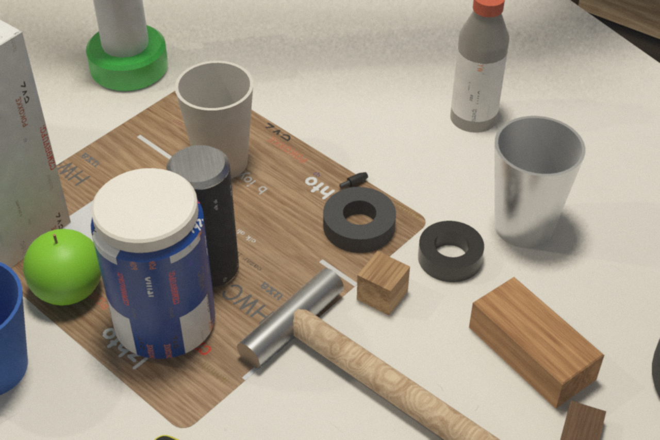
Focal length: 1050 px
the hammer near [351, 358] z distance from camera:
86.7 centimetres.
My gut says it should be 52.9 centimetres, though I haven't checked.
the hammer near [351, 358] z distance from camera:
86.7 centimetres.
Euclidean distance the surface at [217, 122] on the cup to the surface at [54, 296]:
22 centimetres.
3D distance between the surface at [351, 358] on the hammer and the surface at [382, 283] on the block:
7.9 centimetres.
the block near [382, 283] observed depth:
91.1 centimetres.
